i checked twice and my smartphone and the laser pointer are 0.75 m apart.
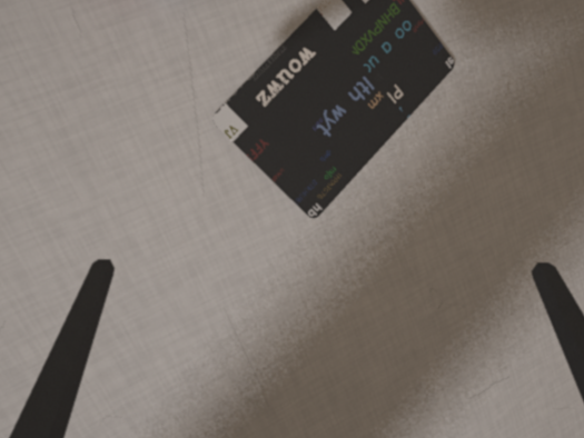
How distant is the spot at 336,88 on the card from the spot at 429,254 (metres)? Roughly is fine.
Roughly 0.08 m

